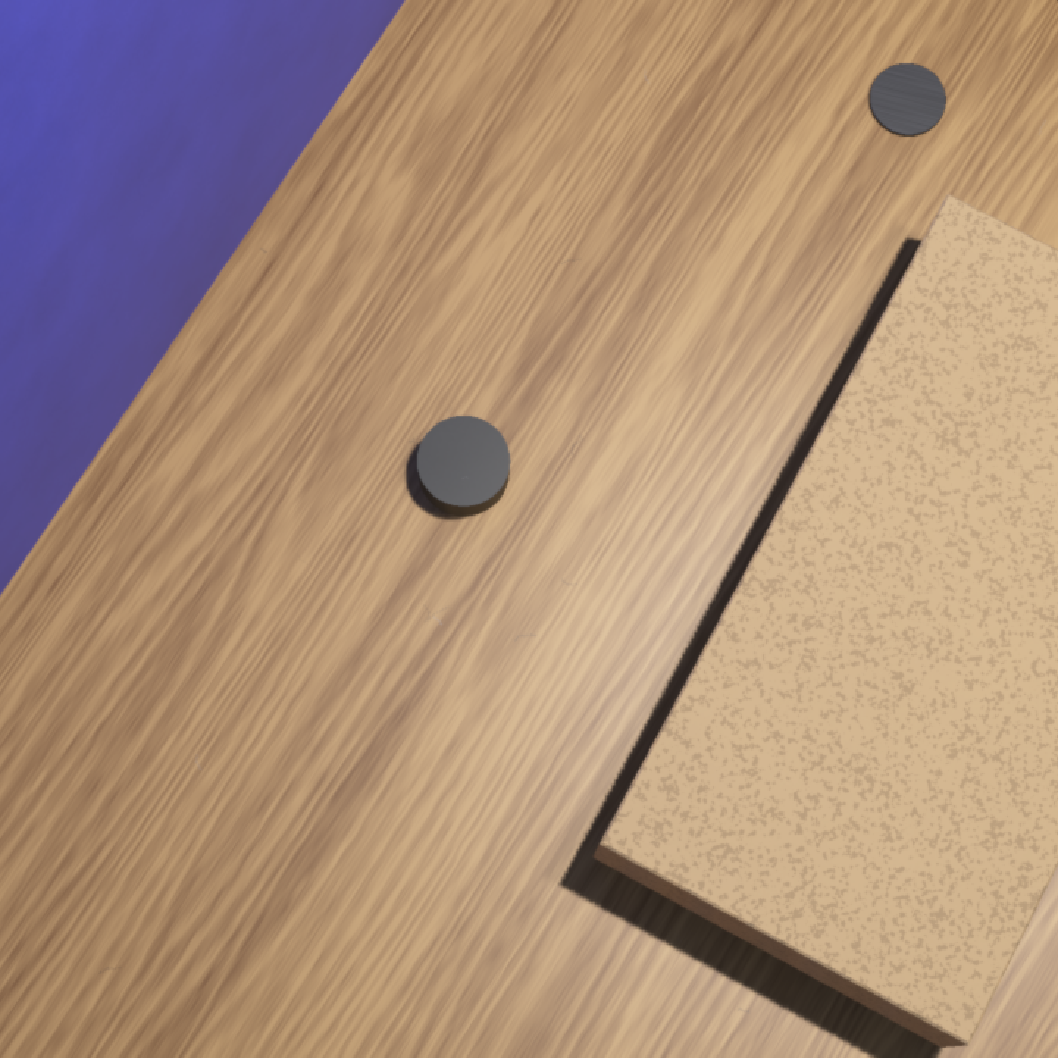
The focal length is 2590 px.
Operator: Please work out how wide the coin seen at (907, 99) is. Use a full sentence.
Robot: The physical width of the coin seen at (907, 99) comes out to 2.5 cm.
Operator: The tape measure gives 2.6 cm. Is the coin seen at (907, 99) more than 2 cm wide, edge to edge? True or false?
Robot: true
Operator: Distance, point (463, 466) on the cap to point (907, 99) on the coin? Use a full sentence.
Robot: Between point (463, 466) on the cap and point (907, 99) on the coin, the distance is 20.1 cm.
